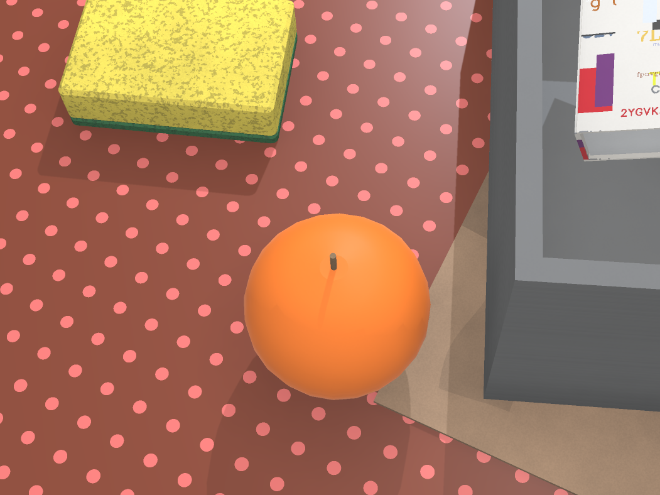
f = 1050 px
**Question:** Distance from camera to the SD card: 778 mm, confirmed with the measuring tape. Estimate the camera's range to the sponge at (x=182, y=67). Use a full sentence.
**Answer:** The z-distance from the camera to the sponge at (x=182, y=67) is 521 mm.

